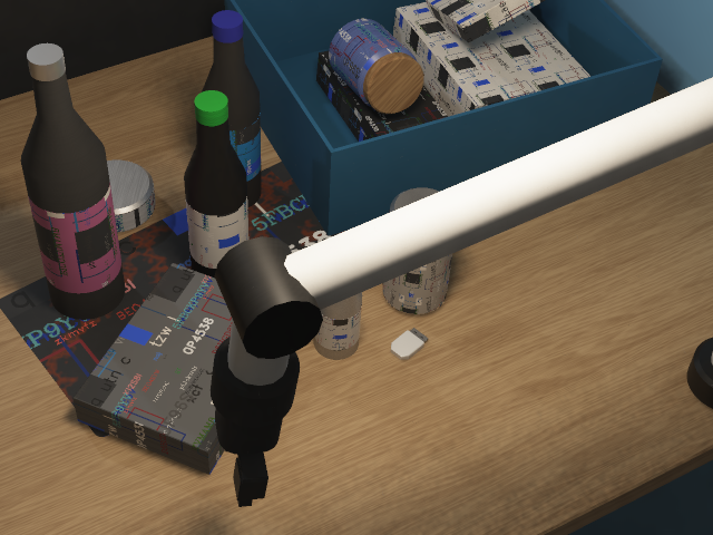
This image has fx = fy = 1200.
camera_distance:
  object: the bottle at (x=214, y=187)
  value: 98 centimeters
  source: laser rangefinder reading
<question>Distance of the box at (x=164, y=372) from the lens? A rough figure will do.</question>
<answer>Roughly 97 centimeters.</answer>
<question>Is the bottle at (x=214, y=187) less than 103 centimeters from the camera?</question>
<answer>Yep.</answer>
